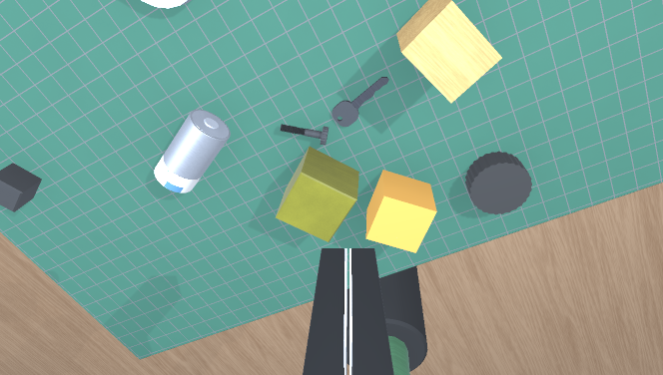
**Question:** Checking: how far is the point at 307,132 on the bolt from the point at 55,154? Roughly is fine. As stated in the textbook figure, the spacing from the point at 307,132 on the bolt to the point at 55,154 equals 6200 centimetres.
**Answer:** I think there's been a mix-up: it looks like 22 centimetres, not 6200 centimetres.

